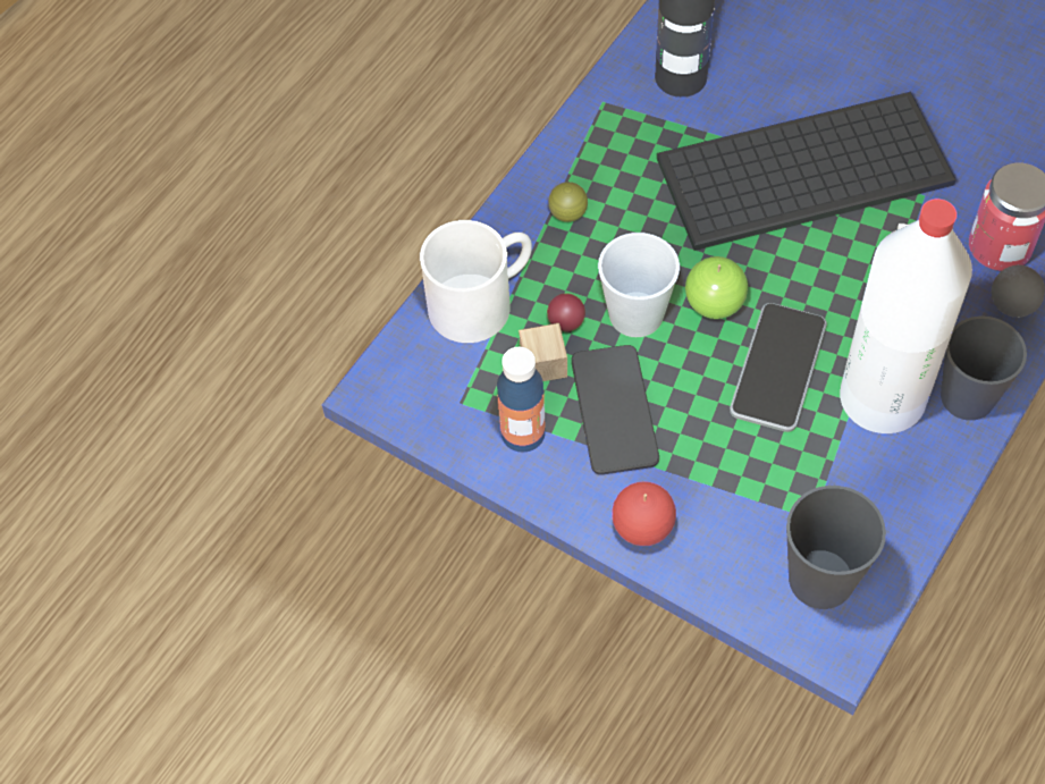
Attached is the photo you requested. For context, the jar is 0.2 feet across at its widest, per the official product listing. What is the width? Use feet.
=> 0.2
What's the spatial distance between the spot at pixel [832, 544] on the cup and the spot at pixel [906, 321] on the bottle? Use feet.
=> 0.7
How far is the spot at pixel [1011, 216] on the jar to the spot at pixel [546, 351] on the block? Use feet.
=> 1.5
